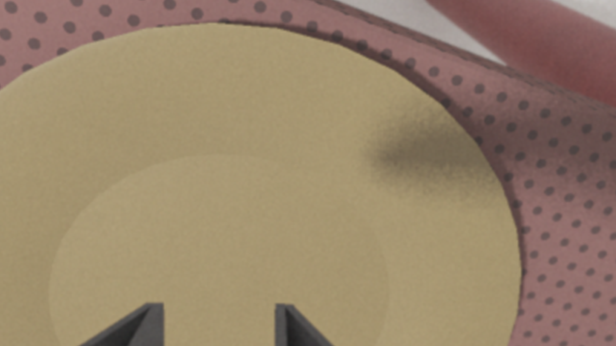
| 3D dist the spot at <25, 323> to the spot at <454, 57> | 20.1 cm |
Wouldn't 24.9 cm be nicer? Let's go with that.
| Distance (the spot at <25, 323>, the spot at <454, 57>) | 20.1 cm |
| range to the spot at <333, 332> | 28.5 cm |
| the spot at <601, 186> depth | 26.9 cm |
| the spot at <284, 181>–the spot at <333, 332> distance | 7.8 cm |
